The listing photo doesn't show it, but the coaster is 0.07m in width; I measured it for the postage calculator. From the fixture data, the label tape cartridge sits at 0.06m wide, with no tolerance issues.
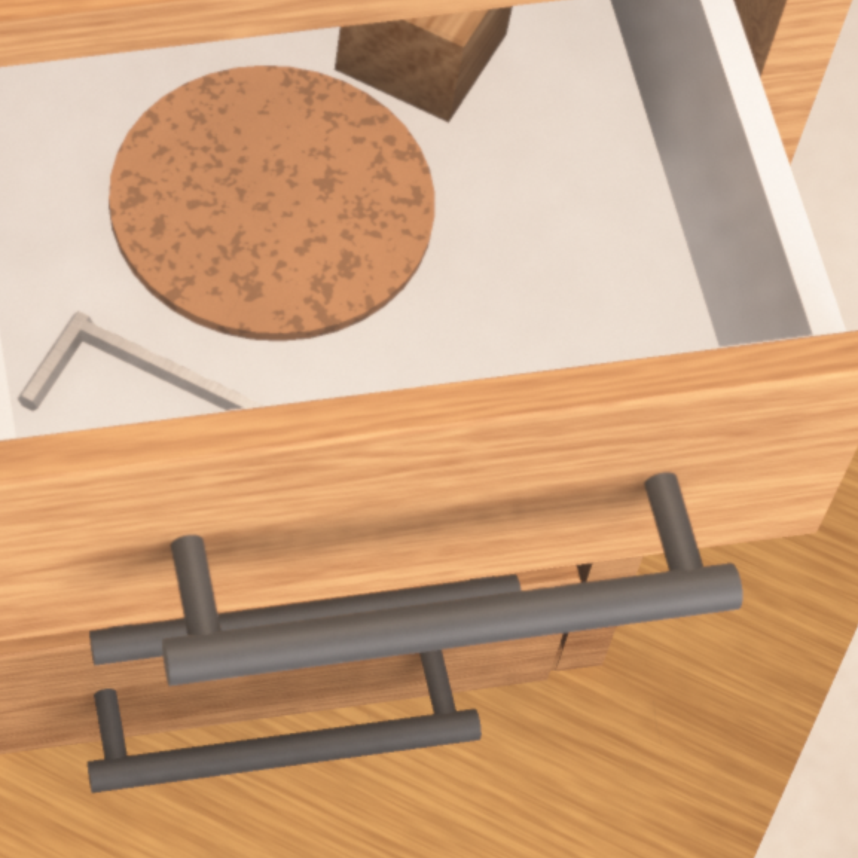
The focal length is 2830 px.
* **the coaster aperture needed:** 0.07m
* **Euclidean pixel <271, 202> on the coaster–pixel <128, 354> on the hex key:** 0.05m
